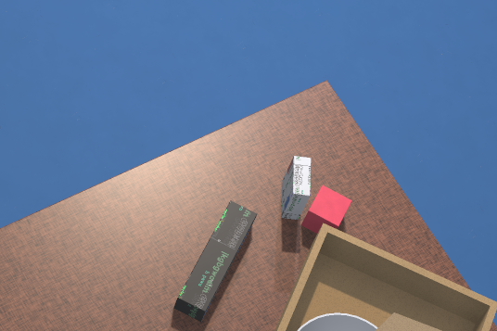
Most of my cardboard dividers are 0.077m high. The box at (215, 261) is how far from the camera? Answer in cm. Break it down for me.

Real size ≈ 4.6 cm
Endpoints: (201, 254), (228, 268)
Size in the image = √((228 - 201)² + (268 - 254)²) = 30 px
Focal length ≈ 1580 px
Distance from the camera = focal length · real size / size in the image = 1580 · 4.6 / 30 = 242.3 cm
